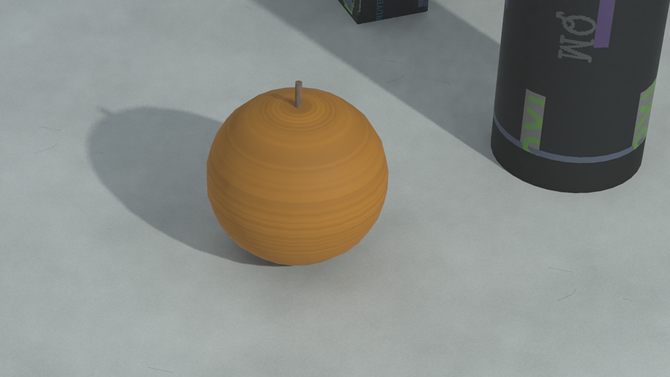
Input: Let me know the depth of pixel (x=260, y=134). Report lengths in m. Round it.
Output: approximately 0.57 metres
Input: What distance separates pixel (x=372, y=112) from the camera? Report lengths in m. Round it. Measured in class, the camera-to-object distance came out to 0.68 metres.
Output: 0.68 metres
